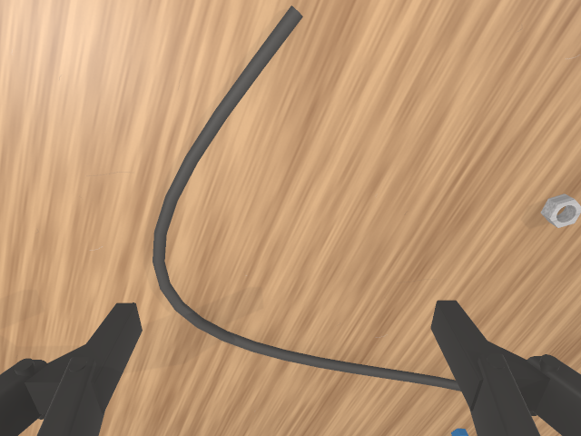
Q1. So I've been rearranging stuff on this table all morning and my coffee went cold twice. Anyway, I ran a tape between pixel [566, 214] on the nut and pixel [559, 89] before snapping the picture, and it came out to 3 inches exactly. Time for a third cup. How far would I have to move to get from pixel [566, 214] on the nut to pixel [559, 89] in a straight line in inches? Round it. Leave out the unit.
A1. 3

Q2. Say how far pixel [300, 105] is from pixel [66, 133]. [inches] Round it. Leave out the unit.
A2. 5

